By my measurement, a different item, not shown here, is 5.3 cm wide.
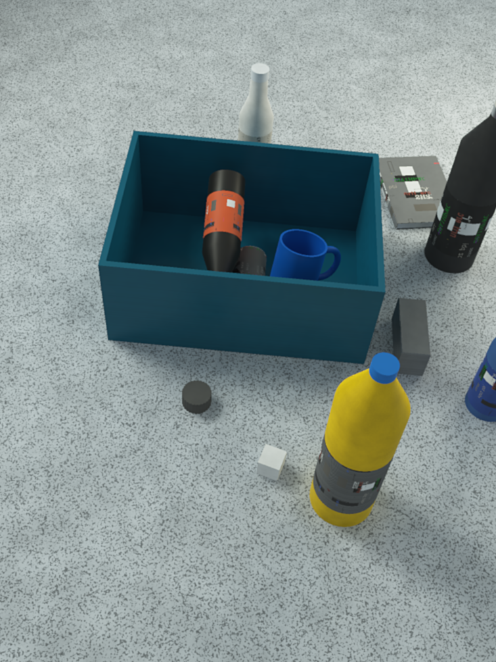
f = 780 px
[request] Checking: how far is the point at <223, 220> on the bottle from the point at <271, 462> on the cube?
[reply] around 38.8 cm
